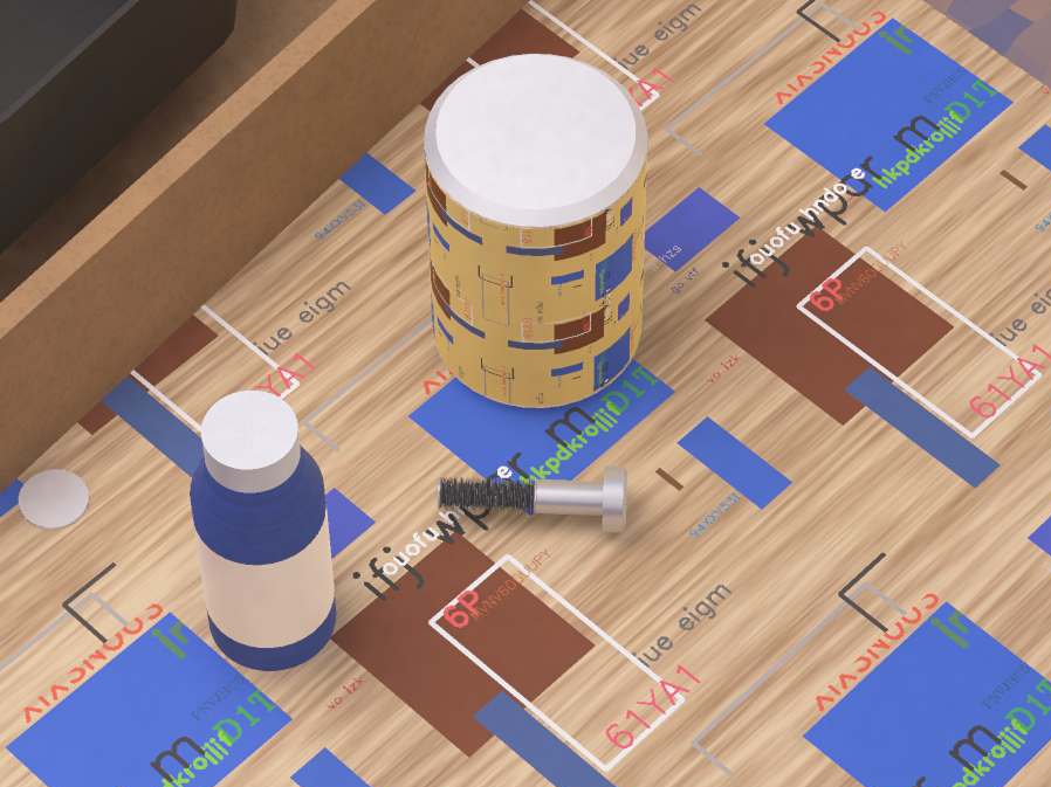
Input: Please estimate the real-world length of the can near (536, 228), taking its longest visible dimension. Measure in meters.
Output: It's 0.126 metres long.
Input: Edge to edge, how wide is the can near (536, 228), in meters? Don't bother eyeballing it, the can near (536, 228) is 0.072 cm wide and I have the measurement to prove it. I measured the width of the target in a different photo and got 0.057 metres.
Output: Roughly 0.072 metres. The 0.072 cm figure must have the wrong number or unit.
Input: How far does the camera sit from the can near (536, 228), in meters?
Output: 1.154 metres.
